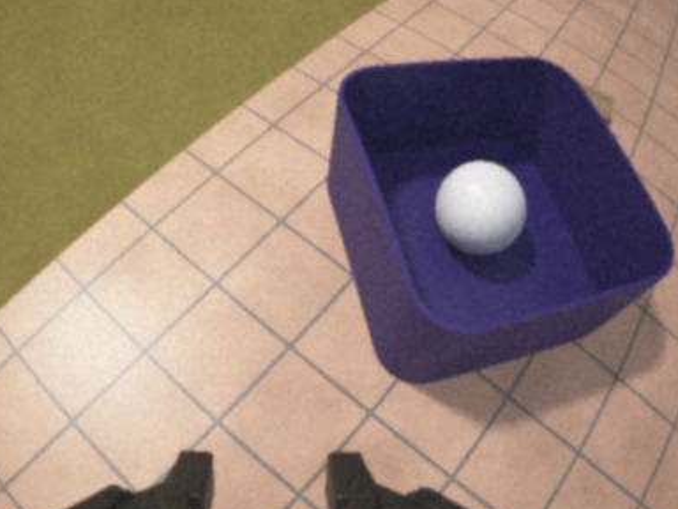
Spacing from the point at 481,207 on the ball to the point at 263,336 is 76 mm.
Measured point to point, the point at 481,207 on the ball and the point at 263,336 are 76 mm apart.
